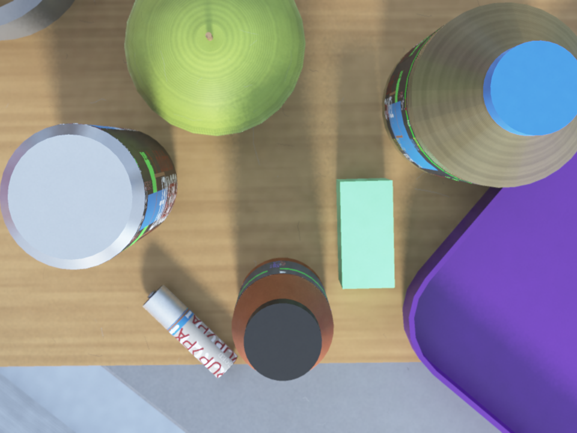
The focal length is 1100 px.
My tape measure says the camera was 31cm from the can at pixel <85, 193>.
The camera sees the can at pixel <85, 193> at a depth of 31cm.
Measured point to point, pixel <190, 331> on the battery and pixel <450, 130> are 14cm apart.
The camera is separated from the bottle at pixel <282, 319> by 33cm.
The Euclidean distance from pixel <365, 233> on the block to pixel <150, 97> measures 9cm.
